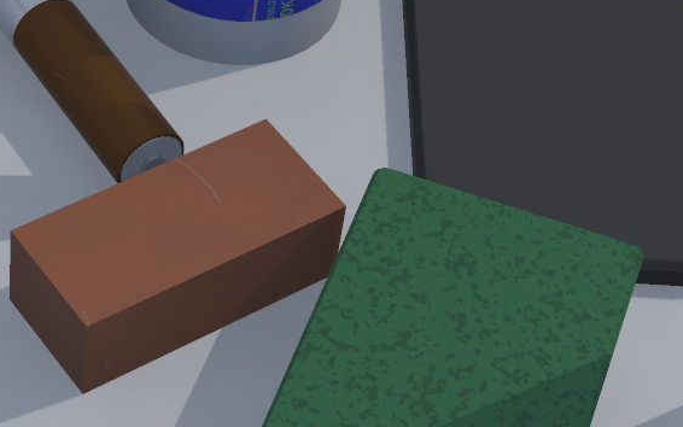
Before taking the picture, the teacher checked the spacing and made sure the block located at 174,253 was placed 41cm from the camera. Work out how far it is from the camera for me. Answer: 41cm.
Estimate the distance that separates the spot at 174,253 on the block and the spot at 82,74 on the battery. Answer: ~5.2cm.
